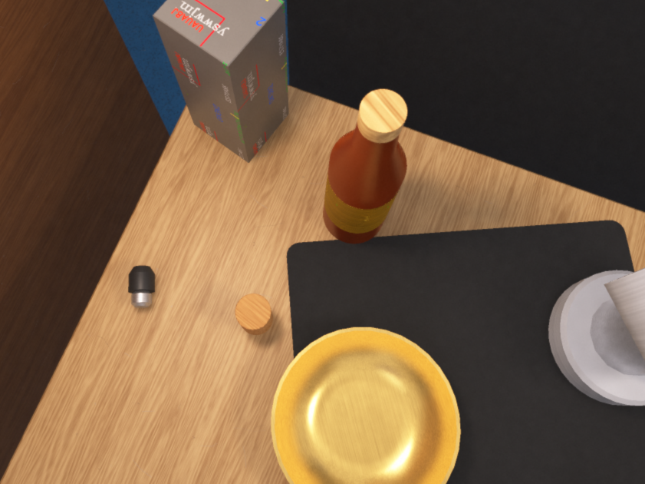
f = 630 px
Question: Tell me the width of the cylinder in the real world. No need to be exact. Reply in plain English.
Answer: In reality, the cylinder is 0.03m wide.

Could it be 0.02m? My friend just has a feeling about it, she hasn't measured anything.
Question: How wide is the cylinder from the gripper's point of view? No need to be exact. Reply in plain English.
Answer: The cylinder measures 0.03m across.

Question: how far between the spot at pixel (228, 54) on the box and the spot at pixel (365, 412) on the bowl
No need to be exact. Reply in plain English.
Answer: The 3D distance between the spot at pixel (228, 54) on the box and the spot at pixel (365, 412) on the bowl comes to 0.33m.

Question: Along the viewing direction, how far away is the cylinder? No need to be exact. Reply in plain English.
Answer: The range from the camera to the cylinder is 0.55m.

